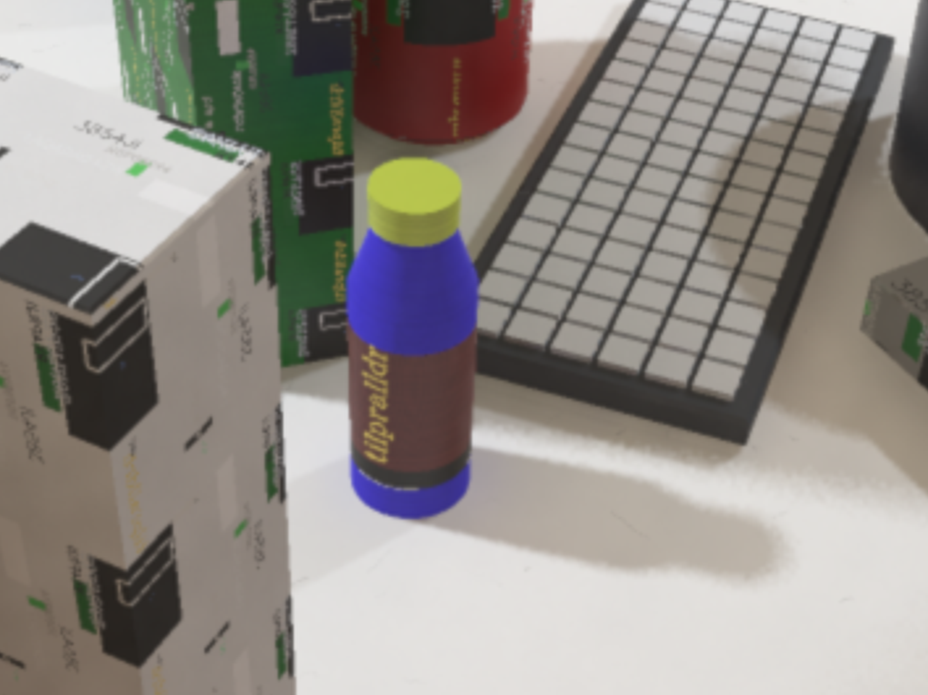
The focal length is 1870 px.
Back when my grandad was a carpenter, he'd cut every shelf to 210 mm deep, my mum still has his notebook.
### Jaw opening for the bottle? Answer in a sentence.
I'd estimate 42 mm.

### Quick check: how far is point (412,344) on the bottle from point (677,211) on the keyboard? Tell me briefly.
Looks like 210 mm.

